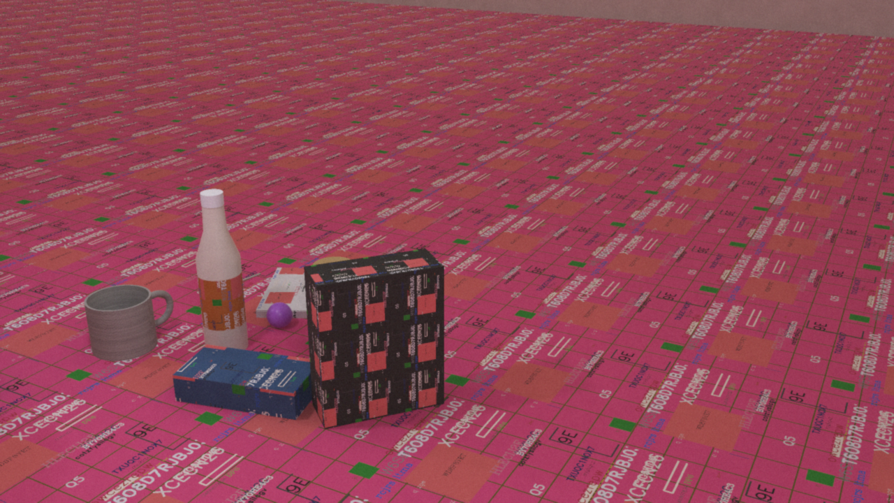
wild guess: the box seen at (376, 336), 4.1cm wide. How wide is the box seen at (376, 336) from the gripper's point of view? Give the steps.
Distance from the camera ≈ 109.1 cm
Edge pixels: (309, 342), (443, 334)
Apparent size = √((443 - 309)² + (342 - 334)²) = 134 px
Focal length ≈ 900 px
Actual size = distance from the camera · apparent size / focal length = 109.1 · 134 / 900 = 16.2 cm
